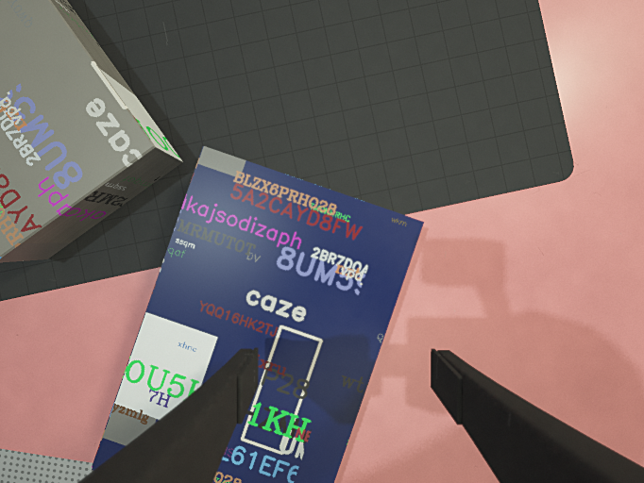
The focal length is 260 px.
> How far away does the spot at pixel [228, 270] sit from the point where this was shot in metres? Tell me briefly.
Roughly 0.135 m.
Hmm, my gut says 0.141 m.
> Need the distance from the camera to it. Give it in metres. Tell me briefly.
Somewhere near 0.135 m.
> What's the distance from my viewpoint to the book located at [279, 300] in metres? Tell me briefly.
0.135 m or so.
